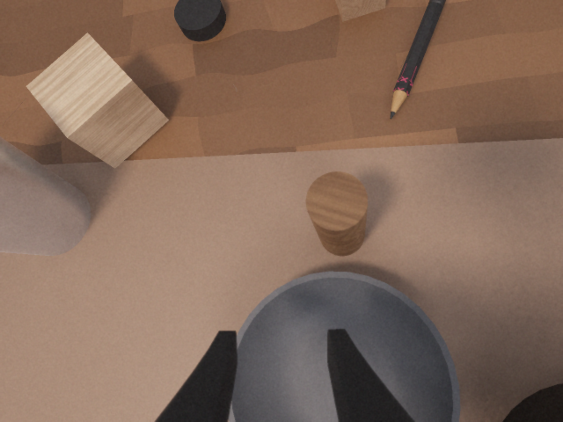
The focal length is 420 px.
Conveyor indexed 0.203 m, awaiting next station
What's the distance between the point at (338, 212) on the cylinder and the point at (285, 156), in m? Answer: Just about 0.093 m.
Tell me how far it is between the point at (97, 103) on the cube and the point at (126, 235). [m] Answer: About 0.081 m, straight-line.
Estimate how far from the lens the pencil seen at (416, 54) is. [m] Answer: I'd estimate 0.25 m.
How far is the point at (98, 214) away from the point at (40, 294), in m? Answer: Roughly 0.061 m.
